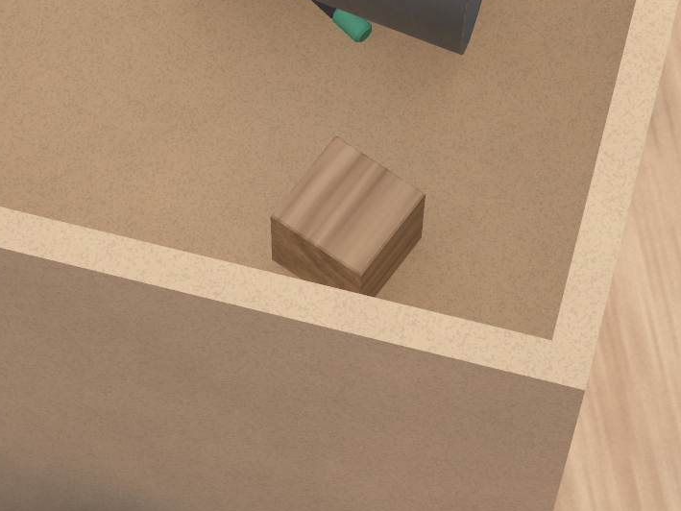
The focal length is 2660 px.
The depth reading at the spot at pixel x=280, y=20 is 0.88 m.
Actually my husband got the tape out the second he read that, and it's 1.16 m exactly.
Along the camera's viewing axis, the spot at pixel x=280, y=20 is 1.16 m out.
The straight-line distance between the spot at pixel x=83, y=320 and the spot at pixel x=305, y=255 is 0.26 m.
